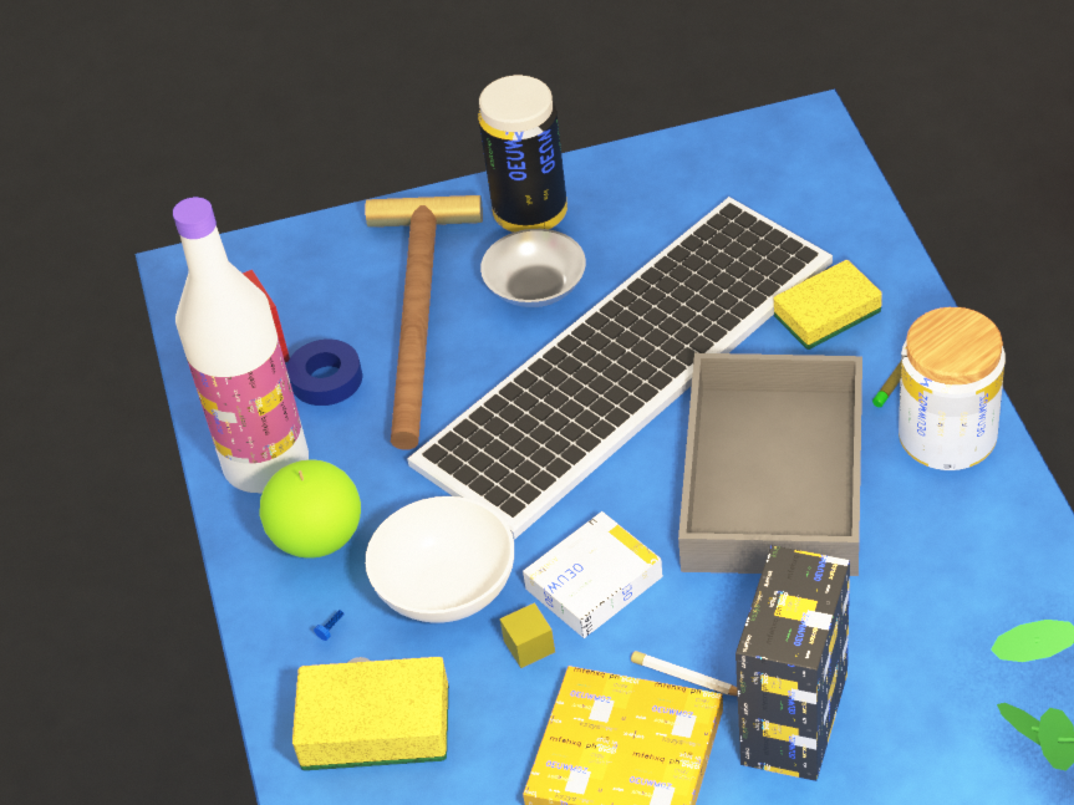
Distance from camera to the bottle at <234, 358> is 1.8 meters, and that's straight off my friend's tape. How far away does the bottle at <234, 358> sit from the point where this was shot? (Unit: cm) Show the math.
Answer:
Depth = 180.0 cm (your figure)
There's nothing to calculate: the depth is 180.0 cm.
